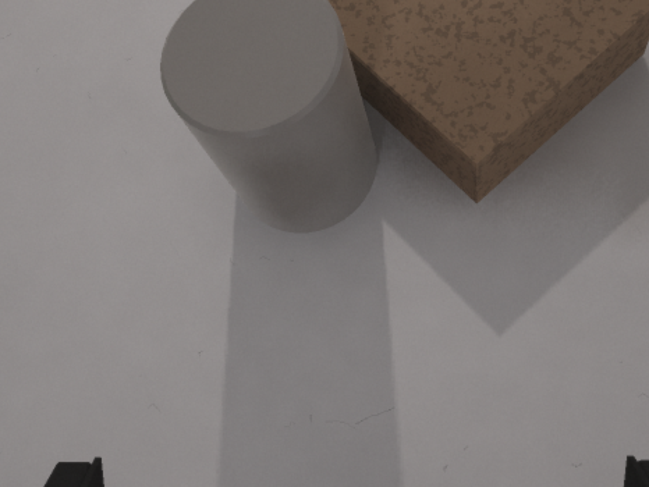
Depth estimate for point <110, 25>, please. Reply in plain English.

The depth of point <110, 25> is 333 millimeters.

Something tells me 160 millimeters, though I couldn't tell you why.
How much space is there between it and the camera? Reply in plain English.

The distance from the camera to point <110, 25> is 333 millimeters.

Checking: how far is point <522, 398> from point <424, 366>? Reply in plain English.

As the crow flies, point <522, 398> to point <424, 366> is 33 millimeters.

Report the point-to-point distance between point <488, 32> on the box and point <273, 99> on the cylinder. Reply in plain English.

Straight-line distance, point <488, 32> on the box to point <273, 99> on the cylinder: 89 millimeters.

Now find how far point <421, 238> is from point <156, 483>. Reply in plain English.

A string stretched from point <156, 483> to point <421, 238> would measure 122 millimeters.

